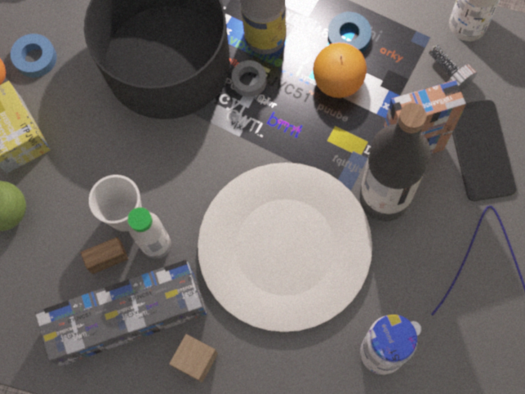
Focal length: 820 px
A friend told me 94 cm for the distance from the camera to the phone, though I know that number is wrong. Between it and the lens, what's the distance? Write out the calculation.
Actual span ≈ 15.3 cm
Edges: (470, 102), (493, 198)
Span in pixels = √((493 − 470)² + (198 − 102)²) = 99 px
Depth = focal length × actual span / span in pixels = 820 × 15.3 / 99 = 126.7 cm
